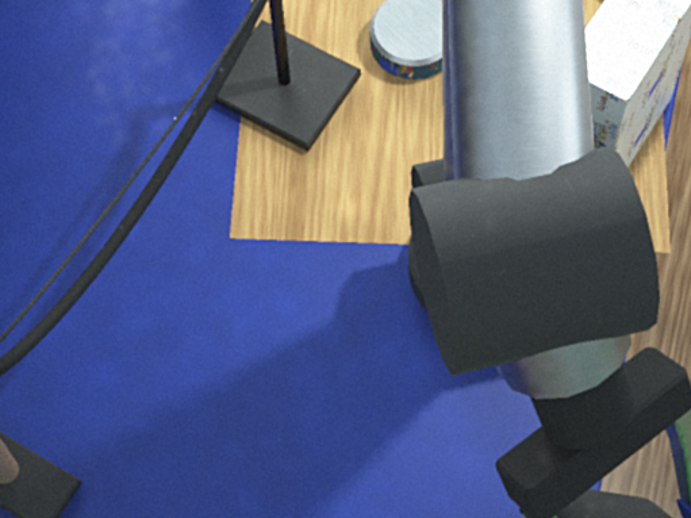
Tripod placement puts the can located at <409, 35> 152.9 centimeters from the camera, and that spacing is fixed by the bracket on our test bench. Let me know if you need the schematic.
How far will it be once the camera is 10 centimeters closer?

142.9 centimeters

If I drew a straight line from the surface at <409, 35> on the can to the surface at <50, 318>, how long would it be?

45.7 centimeters

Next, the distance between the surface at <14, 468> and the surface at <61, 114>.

36 centimeters

